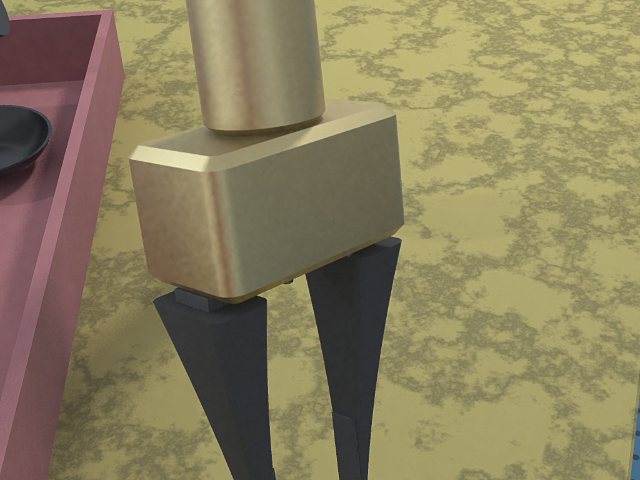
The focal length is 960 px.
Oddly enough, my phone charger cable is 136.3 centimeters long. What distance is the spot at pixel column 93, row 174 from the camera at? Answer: Maybe 81.6 centimeters.
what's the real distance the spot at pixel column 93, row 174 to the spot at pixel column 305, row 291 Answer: About 22.2 centimeters, straight-line.
